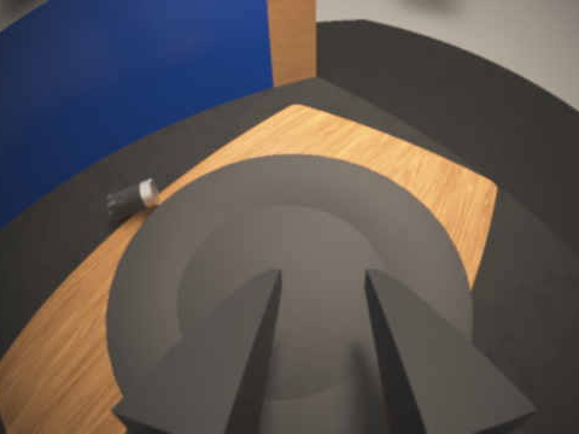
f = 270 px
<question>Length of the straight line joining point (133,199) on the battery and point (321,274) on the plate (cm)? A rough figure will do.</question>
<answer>approximately 18 centimeters</answer>
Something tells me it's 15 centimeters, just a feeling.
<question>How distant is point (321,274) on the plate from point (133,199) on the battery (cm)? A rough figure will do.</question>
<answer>approximately 18 centimeters</answer>
